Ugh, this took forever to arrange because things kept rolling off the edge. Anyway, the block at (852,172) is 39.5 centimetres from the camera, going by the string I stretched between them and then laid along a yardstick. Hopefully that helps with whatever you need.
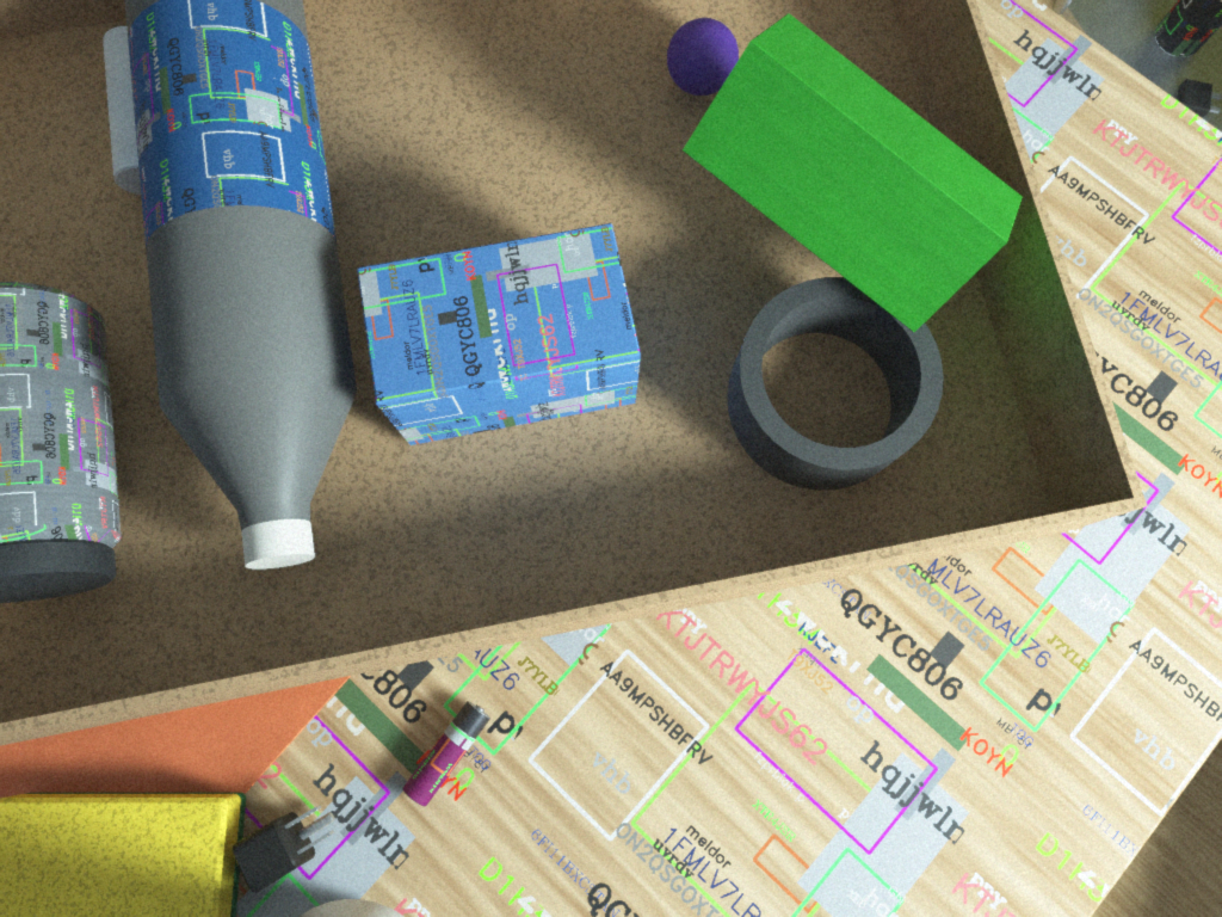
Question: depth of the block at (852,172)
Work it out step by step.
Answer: Depth ≈ 39.5 cm, as given
So the depth is 39.5 cm.
